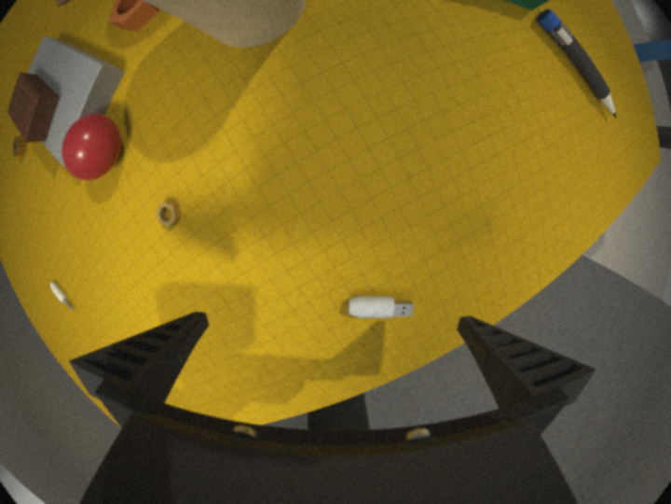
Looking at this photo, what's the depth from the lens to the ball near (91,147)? approximately 7.8 centimeters
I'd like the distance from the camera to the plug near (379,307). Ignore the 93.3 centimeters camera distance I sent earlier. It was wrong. approximately 13.5 centimeters
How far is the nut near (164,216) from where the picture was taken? approximately 12.1 centimeters
